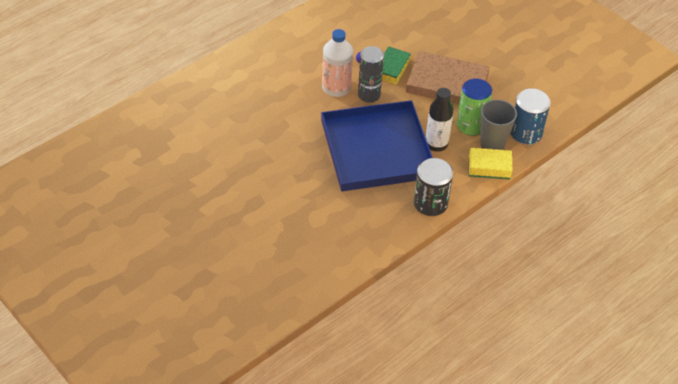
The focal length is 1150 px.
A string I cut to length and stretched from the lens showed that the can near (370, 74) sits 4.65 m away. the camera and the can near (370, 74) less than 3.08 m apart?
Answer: No.
